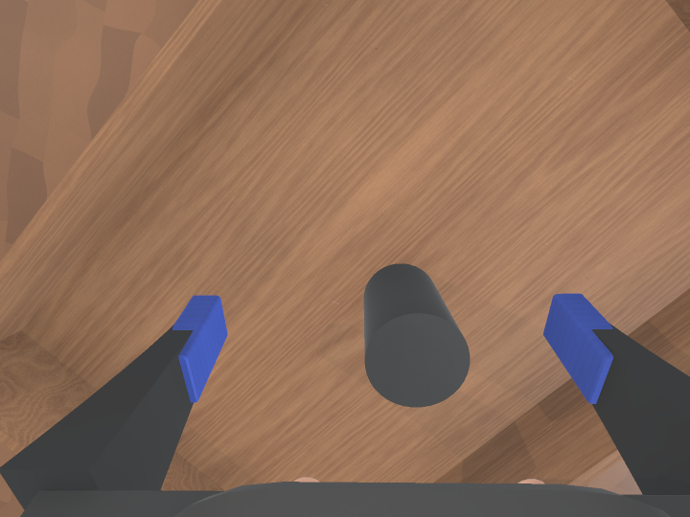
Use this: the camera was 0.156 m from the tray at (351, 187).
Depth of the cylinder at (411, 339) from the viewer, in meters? 0.114 m
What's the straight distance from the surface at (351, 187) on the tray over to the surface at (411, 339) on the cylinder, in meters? 0.068 m
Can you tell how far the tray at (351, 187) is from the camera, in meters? 0.156 m
